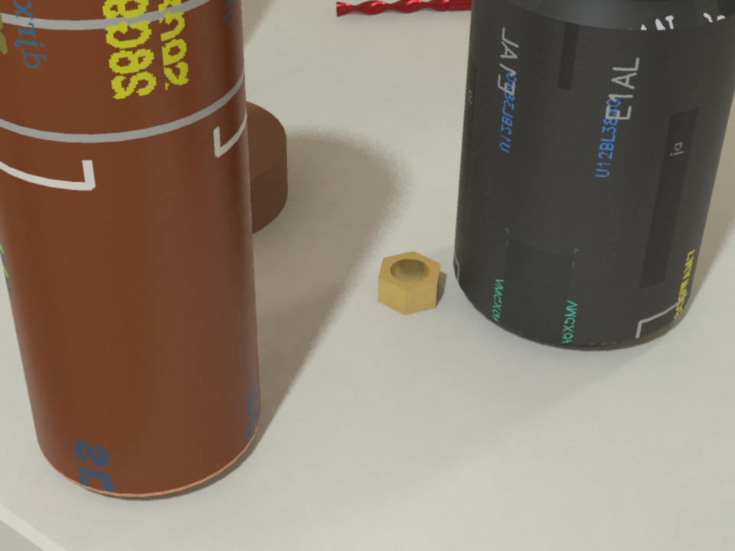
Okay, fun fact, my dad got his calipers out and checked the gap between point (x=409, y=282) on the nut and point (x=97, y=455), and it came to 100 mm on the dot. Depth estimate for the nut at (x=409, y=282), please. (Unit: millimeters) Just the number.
326
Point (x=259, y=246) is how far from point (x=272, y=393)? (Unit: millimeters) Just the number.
63
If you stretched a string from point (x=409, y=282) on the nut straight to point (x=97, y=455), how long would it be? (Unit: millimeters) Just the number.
100
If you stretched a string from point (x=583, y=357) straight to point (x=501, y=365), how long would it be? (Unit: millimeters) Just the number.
22
